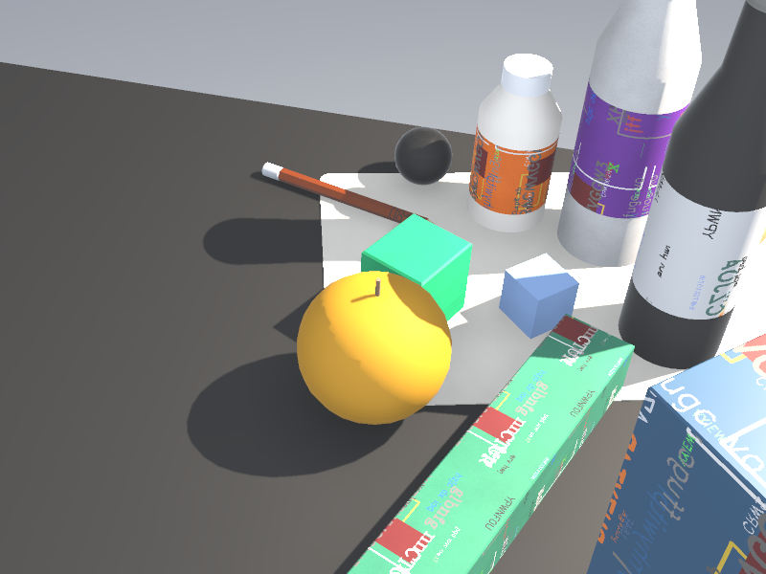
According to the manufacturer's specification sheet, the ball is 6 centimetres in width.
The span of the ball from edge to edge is 6 centimetres.
